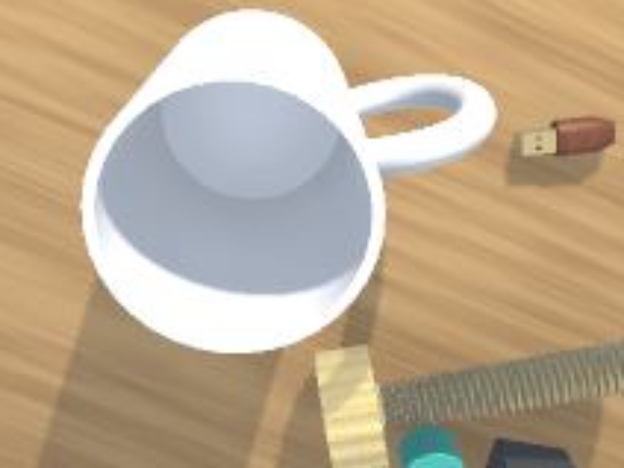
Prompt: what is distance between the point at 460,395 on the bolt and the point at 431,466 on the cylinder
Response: 4cm

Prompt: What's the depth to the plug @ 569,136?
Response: 29.7cm

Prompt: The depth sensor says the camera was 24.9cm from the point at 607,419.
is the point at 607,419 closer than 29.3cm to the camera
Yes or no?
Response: yes

